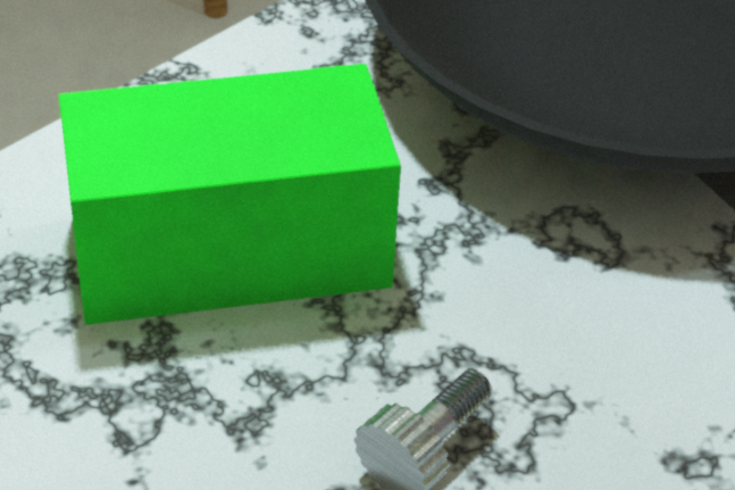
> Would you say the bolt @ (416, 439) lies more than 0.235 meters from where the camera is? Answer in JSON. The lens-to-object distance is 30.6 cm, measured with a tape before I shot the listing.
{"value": true}
